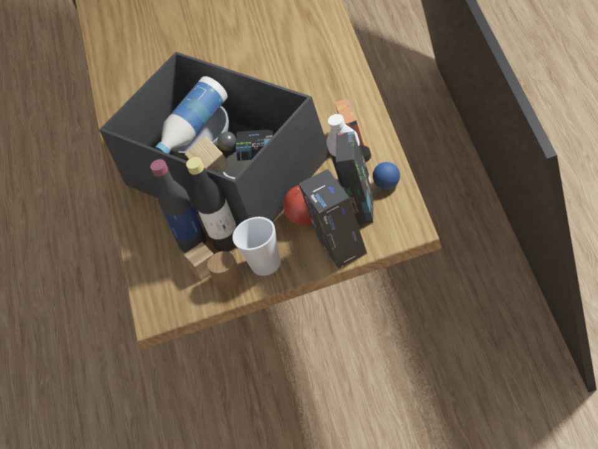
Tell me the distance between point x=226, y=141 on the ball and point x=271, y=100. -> Approximately 0.14 metres.
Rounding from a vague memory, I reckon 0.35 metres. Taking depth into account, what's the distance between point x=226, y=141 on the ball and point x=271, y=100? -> Approximately 0.14 metres.
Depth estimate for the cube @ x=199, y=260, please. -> Approximately 2.89 metres.
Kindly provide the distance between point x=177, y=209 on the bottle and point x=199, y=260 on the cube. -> Approximately 0.11 metres.
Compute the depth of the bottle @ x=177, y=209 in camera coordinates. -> Approximately 2.88 metres.
